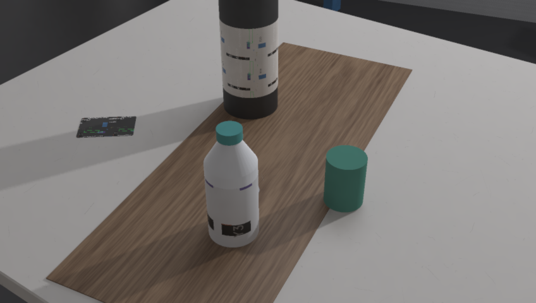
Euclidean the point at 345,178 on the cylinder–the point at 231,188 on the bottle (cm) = 15.5
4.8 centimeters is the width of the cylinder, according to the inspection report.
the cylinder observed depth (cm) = 76.1
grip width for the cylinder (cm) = 4.8
